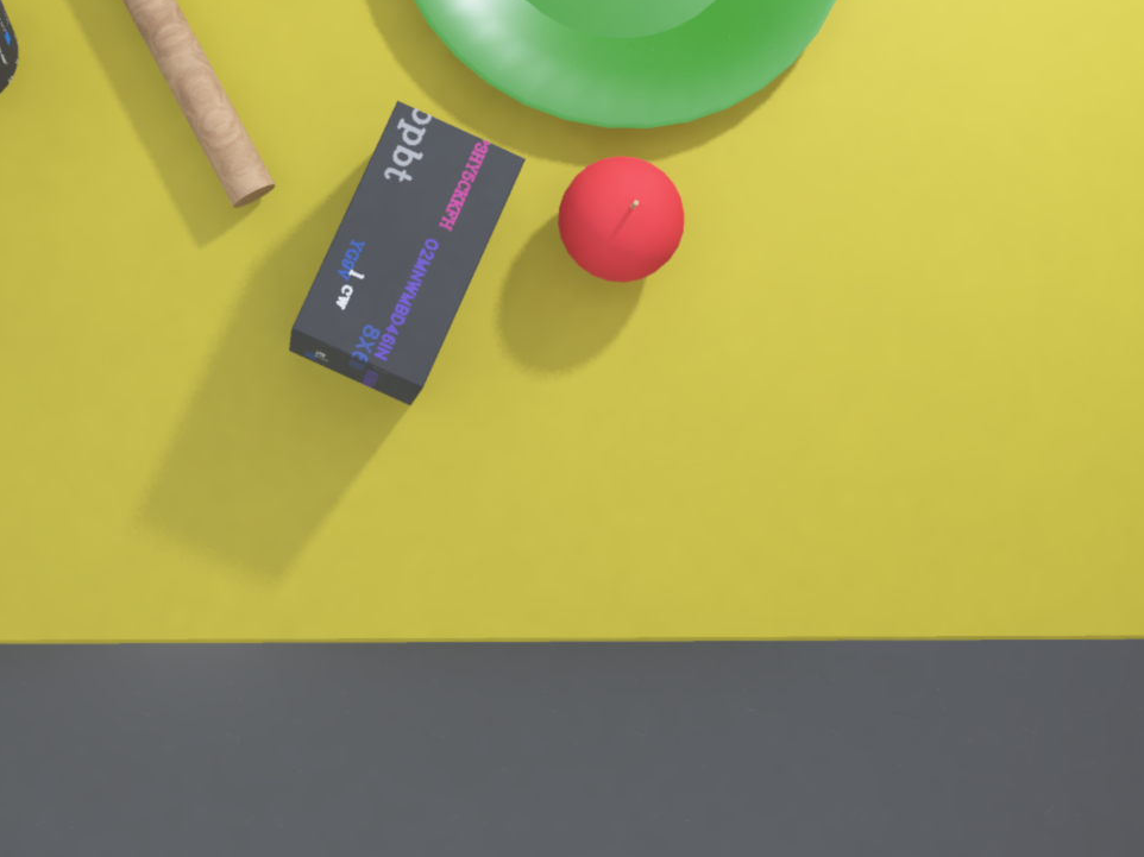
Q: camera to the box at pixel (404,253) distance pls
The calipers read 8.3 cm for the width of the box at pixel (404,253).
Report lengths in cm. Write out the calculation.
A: Real size ≈ 8.3 cm (your figure)
Edges: (340, 224), (469, 282)
Apparent size = √((469 - 340)² + (282 - 224)²) = 141 px
Focal length ≈ 1910 px
Depth = focal length · real size / apparent size = 1910 · 8.3 / 141 = 112.4 cm
